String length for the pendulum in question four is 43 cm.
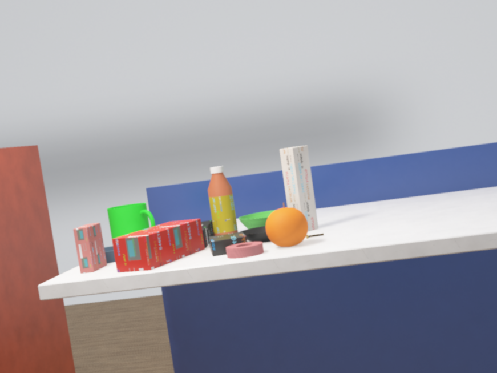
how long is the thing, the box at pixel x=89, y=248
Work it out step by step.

Distance ≈ 161.9 cm
Edges: (86, 224), (94, 272)
Size in pixels = √((94 - 86)² + (272 - 224)²) = 49 px
Focal length ≈ 830 px
Real size = distance · size in pixels / focal length = 161.9 · 49 / 830 = 9.6 cm
